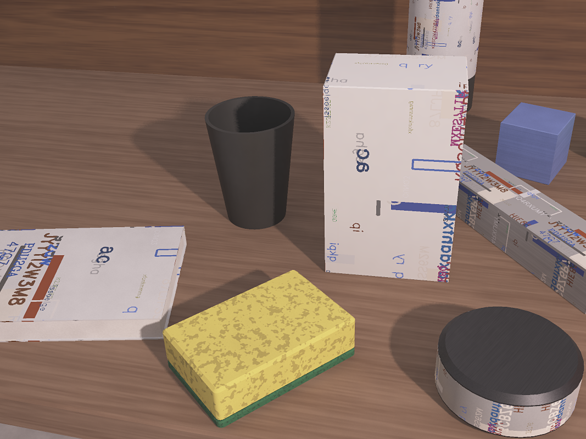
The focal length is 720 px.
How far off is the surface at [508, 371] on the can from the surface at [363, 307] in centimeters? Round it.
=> 13 centimeters
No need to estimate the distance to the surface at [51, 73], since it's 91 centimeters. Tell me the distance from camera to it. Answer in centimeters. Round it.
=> 91 centimeters
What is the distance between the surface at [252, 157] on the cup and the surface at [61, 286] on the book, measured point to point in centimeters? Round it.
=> 17 centimeters
